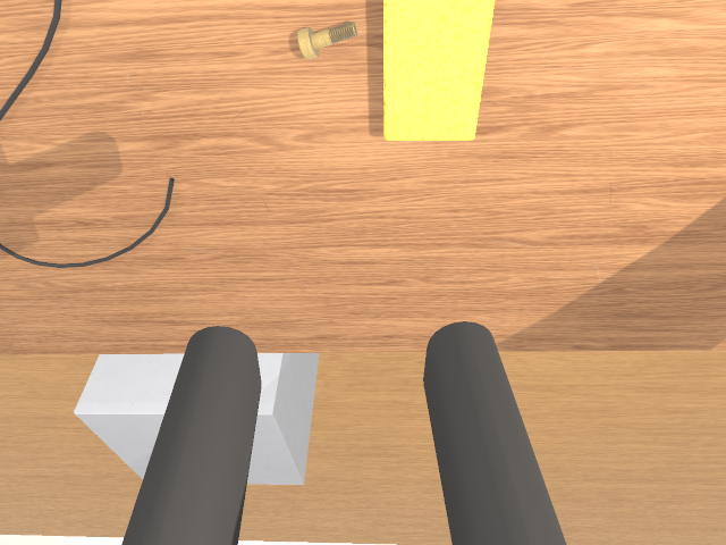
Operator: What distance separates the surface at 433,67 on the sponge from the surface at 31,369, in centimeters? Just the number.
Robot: 267.1
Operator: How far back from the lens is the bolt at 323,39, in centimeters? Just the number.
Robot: 34.9
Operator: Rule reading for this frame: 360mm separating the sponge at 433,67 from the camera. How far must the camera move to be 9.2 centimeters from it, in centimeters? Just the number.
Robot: 26.8
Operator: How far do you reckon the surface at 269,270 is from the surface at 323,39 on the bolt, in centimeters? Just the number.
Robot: 26.9
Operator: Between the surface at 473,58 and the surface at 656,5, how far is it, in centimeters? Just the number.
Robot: 12.6
